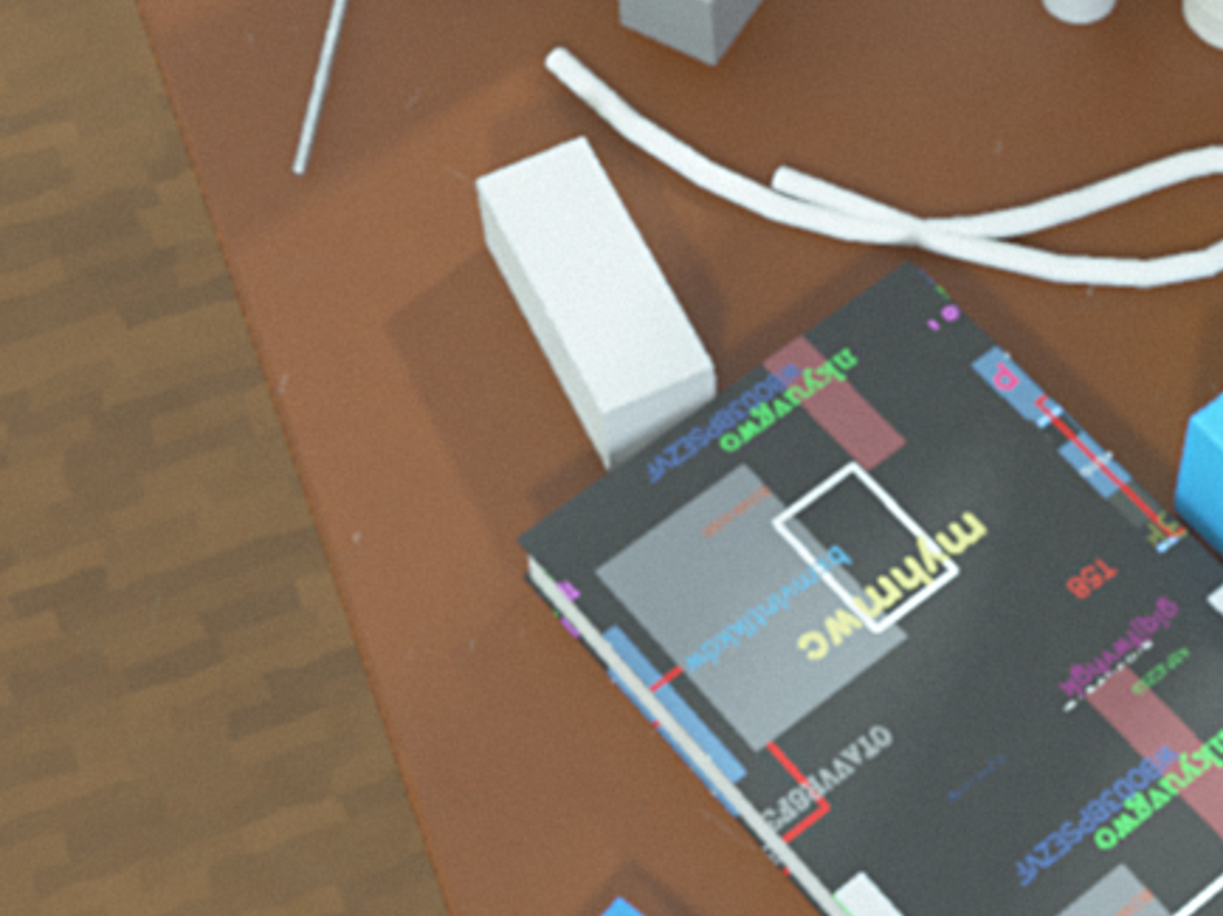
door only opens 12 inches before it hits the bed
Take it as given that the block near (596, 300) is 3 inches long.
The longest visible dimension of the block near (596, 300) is 3 inches.
